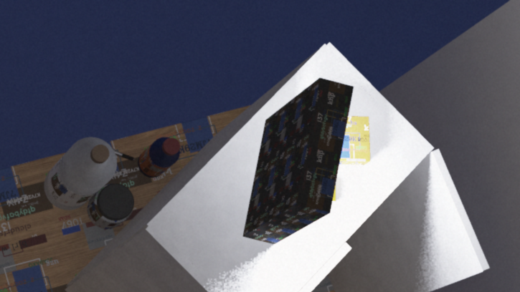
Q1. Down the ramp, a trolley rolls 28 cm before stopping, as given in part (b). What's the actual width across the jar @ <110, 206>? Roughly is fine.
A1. Edge to edge, the jar @ <110, 206> spans 7 cm.

